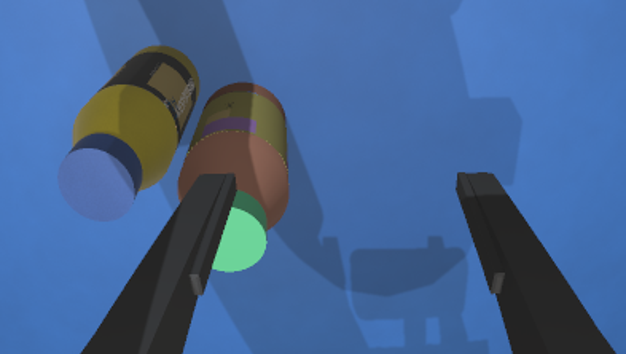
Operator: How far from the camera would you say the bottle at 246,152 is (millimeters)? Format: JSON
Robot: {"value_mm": 207}
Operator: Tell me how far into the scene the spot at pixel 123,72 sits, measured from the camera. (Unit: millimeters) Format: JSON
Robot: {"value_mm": 221}
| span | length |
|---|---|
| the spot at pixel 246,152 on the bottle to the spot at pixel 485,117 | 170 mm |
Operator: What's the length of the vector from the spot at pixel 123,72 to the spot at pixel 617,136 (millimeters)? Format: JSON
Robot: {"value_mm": 329}
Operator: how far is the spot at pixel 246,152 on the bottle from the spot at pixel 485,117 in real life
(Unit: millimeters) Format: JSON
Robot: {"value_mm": 170}
